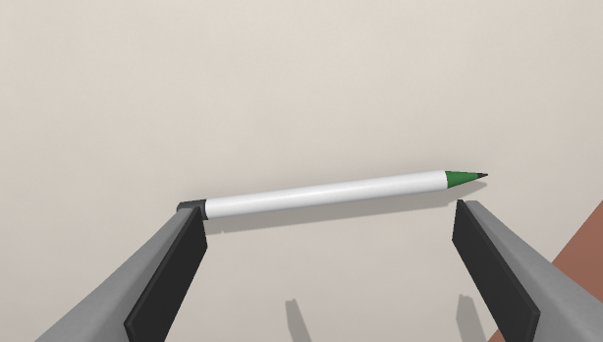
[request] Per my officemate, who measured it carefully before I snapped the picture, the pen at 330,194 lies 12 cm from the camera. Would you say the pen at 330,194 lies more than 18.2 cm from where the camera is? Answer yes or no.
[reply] no
